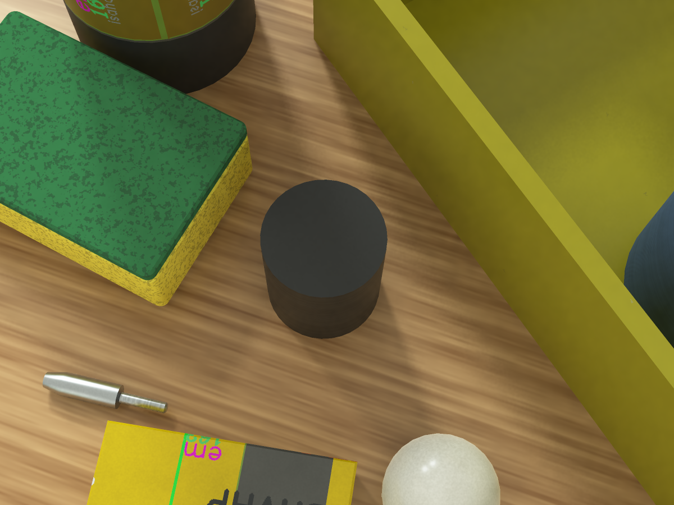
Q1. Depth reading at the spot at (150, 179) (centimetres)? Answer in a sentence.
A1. The spot at (150, 179) sits about 35.1 centimeters away.

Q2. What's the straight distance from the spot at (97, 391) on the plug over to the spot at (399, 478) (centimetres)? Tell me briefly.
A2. Roughly 11.4 centimeters in a straight line.

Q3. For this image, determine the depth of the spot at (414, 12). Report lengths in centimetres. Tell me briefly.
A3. Looks like 41.8 centimeters.

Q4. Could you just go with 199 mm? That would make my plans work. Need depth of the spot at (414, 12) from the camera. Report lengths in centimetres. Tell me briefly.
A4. 41.8 centimeters or so.

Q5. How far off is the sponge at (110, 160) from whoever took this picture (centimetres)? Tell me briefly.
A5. Looks like 35.3 centimeters.

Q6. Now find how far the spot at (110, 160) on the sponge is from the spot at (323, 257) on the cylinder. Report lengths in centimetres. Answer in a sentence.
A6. They're about 8.9 centimeters apart.

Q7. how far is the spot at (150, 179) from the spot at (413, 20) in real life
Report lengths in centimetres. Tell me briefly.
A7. Straight line: 10.9 centimeters.

